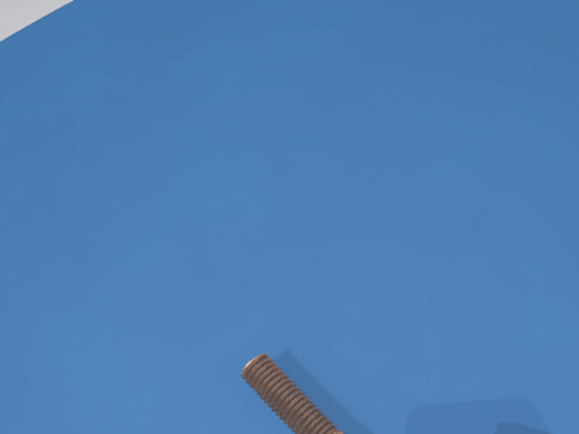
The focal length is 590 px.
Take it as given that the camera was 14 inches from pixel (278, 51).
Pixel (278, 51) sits 14 inches from the camera.
